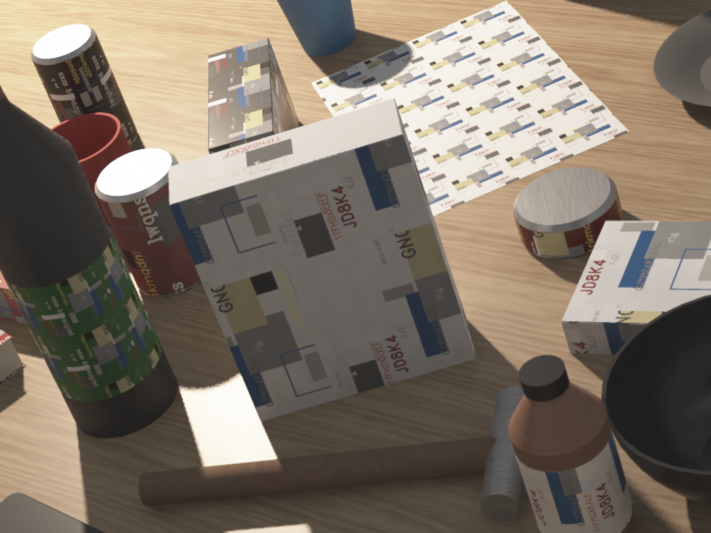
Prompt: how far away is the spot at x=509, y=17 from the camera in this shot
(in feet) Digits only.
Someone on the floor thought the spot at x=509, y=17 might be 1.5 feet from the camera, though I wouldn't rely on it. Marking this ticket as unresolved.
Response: 6.2

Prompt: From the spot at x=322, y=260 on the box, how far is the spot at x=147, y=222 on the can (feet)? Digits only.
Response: 0.8

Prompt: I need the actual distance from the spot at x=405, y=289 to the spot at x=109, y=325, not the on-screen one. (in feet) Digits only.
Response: 0.8

